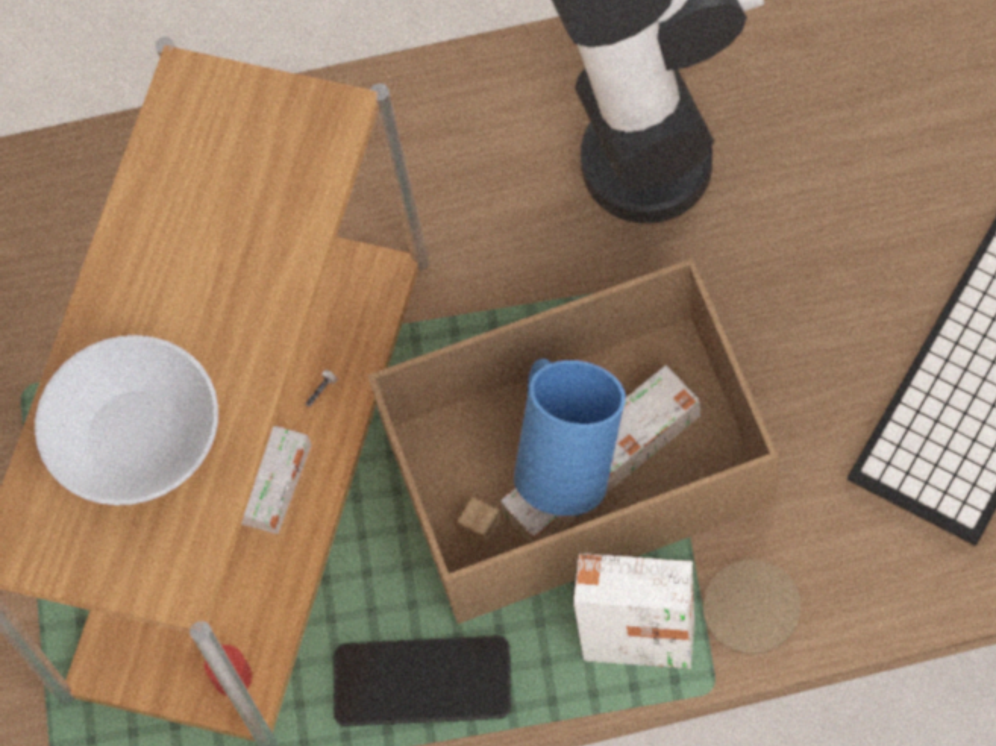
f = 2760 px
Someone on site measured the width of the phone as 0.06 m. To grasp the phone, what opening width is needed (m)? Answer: 0.06 m
